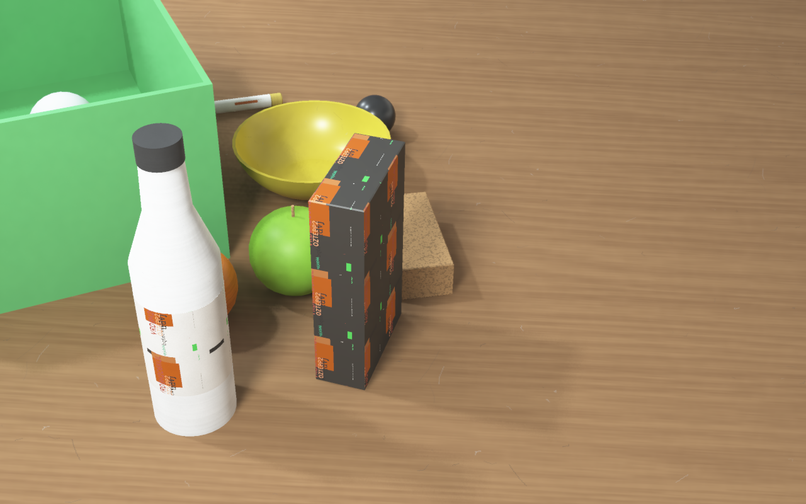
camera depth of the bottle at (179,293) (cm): 67
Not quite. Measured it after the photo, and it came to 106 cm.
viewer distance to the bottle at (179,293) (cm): 106
